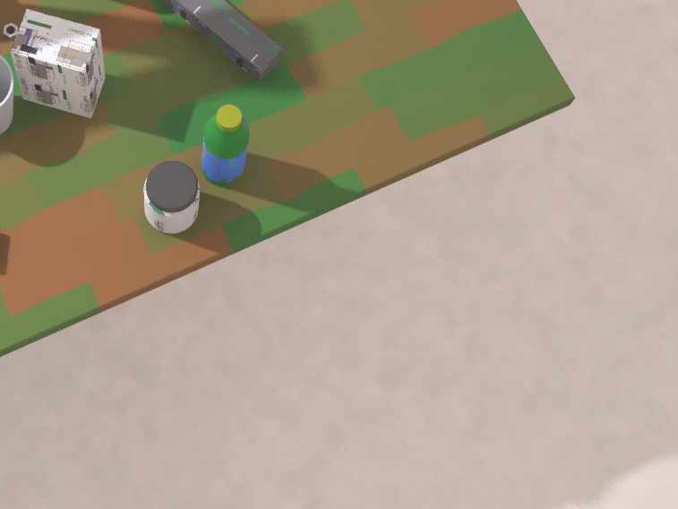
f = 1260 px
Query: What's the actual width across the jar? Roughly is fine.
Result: 7 cm
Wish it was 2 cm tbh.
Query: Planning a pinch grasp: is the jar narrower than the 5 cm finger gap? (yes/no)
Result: no
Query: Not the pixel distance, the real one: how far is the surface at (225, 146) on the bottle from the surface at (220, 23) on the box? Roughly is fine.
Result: 24 cm
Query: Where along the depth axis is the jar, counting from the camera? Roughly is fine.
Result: 155 cm
